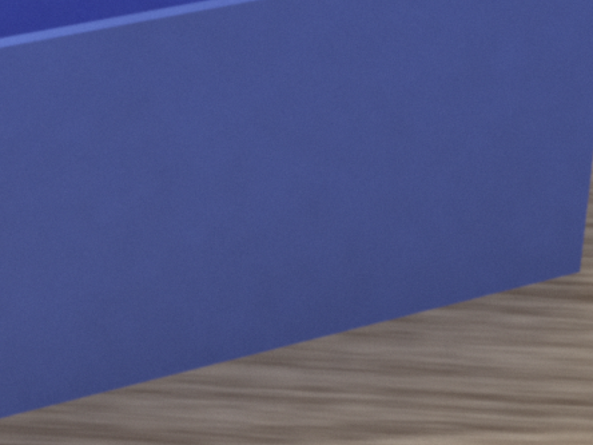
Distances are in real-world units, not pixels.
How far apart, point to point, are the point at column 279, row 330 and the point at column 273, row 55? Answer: 135 mm
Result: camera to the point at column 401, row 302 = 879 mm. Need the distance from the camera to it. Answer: 879 mm
